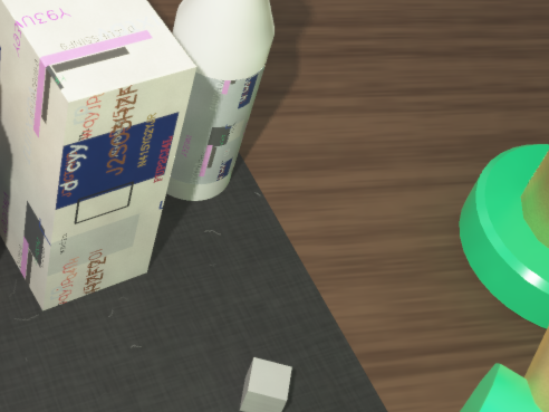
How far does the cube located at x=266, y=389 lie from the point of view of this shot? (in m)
0.542
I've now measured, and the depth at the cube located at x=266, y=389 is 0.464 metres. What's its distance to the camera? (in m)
0.464
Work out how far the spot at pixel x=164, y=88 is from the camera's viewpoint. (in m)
0.408
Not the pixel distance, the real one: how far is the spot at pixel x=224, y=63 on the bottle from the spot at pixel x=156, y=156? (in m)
0.059
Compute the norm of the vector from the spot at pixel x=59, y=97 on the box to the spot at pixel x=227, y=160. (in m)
0.152
